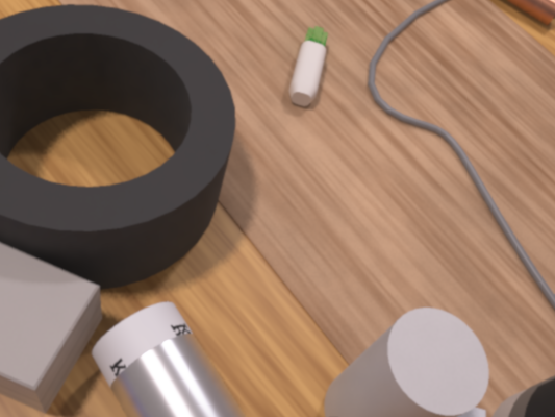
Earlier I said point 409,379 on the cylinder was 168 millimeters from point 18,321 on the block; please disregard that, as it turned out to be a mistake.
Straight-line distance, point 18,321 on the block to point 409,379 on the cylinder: 124 millimeters.
